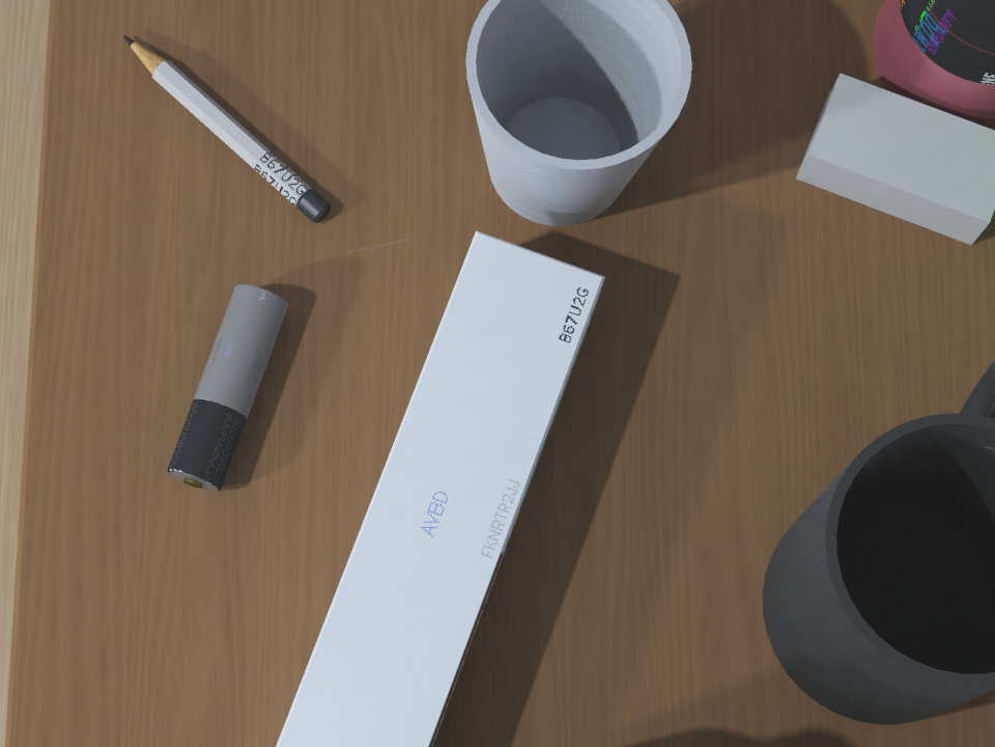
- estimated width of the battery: 2 centimetres
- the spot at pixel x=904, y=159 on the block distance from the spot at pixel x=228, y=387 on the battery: 23 centimetres
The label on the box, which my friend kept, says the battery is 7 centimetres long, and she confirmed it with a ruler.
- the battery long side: 7 centimetres
